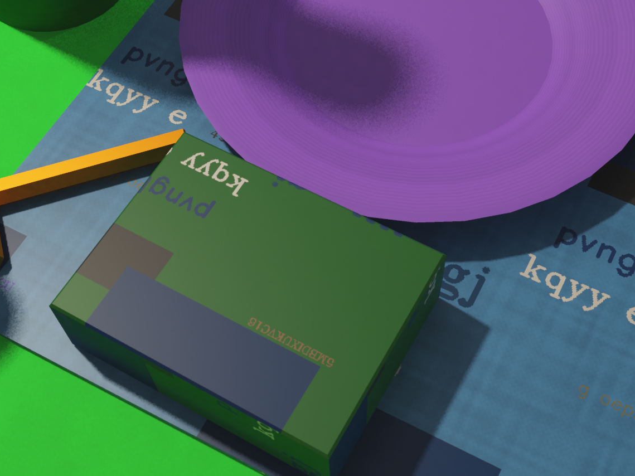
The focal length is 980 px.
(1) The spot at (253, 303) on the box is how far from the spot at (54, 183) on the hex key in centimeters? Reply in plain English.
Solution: A straight line from the spot at (54, 183) on the hex key to the spot at (253, 303) on the box would be 9 cm long.
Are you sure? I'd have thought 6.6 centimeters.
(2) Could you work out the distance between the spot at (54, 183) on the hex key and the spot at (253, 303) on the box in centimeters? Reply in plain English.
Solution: Between the spot at (54, 183) on the hex key and the spot at (253, 303) on the box, the distance is 9 cm.
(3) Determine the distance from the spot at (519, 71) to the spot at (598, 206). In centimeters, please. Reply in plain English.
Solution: The straight-line distance between the spot at (519, 71) and the spot at (598, 206) is 5.7 cm.
